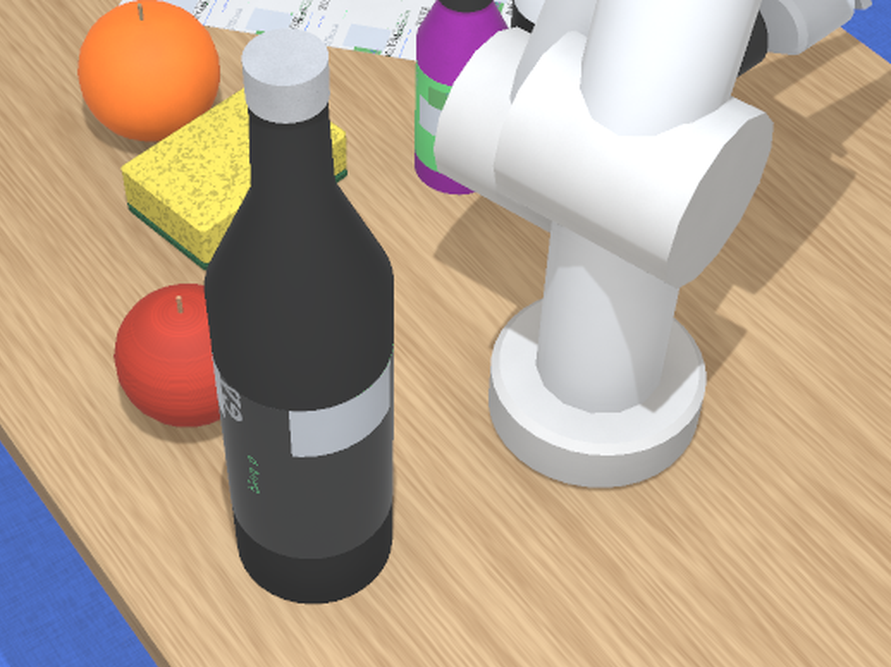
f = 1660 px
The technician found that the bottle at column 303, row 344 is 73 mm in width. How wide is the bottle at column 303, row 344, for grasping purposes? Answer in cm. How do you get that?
Actual size = 7.3 cm (given)
Answer: 7.3 cm
